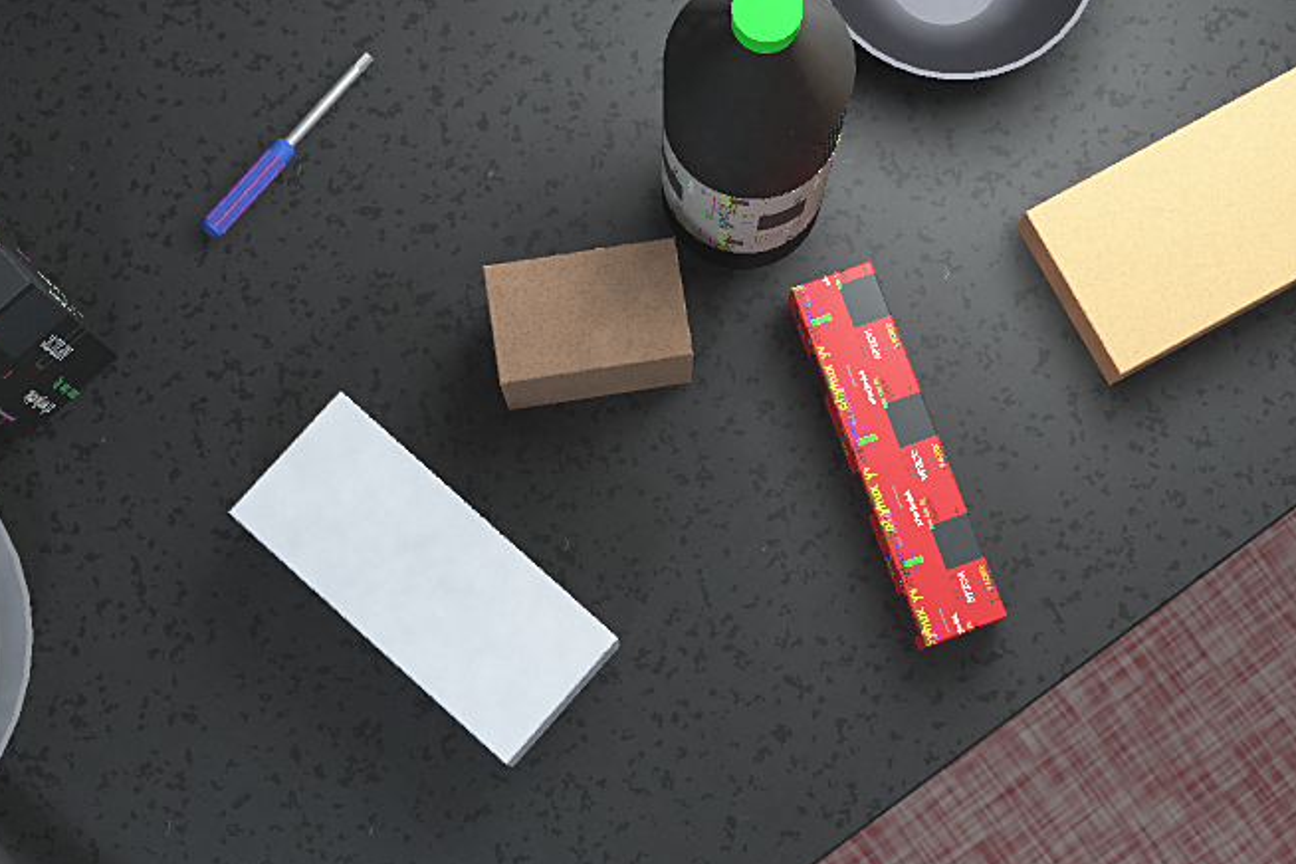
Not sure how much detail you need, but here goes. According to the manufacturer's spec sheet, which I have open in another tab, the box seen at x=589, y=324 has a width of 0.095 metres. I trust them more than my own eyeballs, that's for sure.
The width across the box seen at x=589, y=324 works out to 0.095 metres.
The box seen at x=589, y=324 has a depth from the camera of 1.206 metres.
